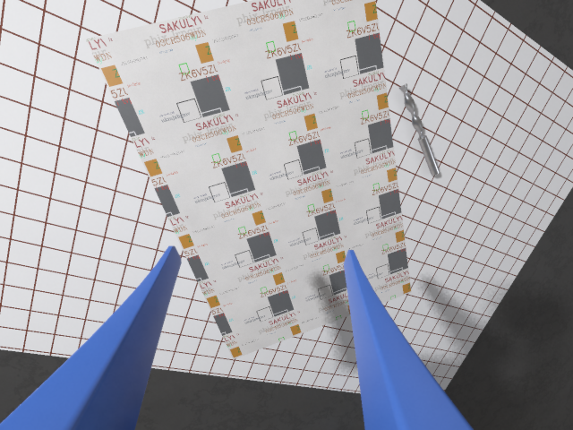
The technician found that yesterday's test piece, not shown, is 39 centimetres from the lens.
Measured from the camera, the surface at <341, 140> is 21.7 centimetres away.
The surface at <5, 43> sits 15.8 centimetres from the camera.
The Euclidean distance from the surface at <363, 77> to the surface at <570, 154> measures 25.9 centimetres.
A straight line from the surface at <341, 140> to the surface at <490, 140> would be 15.7 centimetres long.
